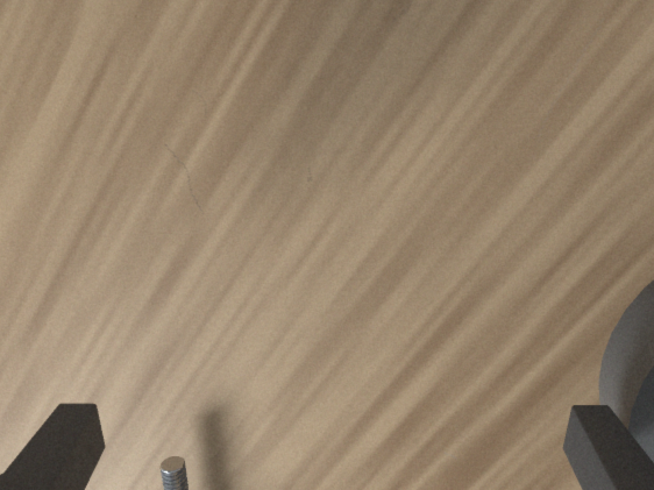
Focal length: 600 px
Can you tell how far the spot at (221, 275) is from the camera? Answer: 13.4 cm
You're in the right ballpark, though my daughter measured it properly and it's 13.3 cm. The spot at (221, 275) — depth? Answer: 13.3 cm
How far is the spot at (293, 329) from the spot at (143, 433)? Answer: 5 cm
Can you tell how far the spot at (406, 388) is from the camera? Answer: 13.6 cm
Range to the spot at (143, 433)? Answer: 15.1 cm
